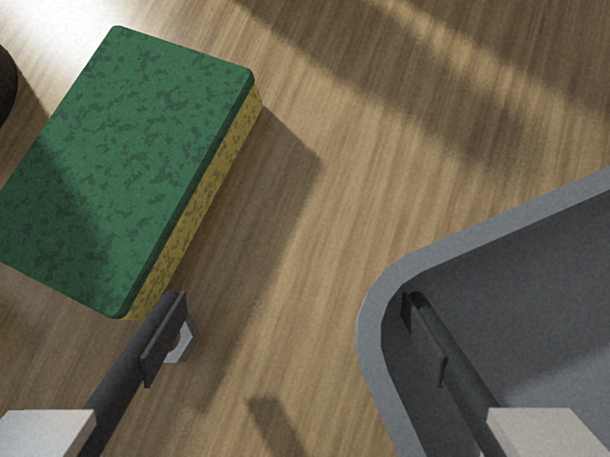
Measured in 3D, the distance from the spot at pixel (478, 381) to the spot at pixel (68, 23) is 26cm.
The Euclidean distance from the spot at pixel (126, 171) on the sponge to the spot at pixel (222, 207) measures 4cm.
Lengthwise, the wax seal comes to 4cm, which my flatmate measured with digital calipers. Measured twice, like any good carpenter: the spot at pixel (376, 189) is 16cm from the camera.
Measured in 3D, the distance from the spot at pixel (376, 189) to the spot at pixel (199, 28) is 12cm.
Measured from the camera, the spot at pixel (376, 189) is 16cm away.
